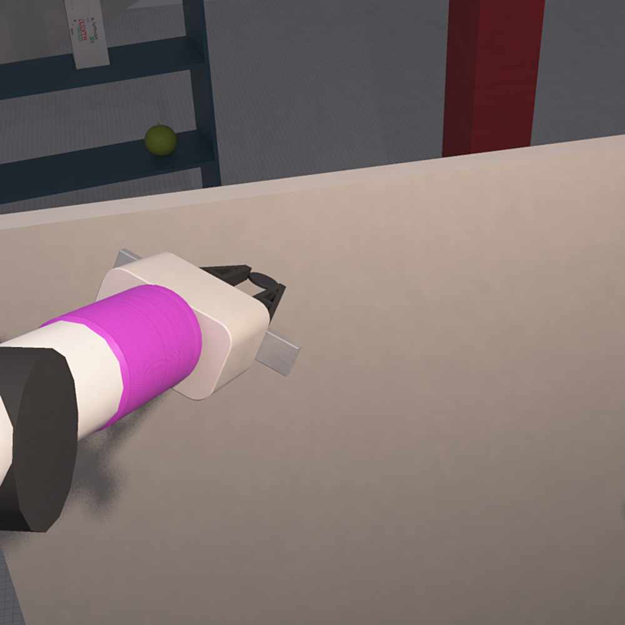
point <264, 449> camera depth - 0.82 m
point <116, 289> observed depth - 0.46 m
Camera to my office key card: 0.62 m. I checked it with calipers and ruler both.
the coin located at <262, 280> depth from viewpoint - 0.57 m
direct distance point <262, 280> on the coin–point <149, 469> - 0.29 m
